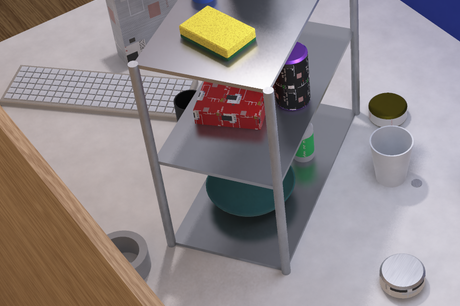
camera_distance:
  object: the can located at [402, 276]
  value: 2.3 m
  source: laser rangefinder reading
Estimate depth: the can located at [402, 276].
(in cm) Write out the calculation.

Distance from the camera ≈ 230.0 cm (given)
No estimate is needed, so the answer is 230.0 cm.
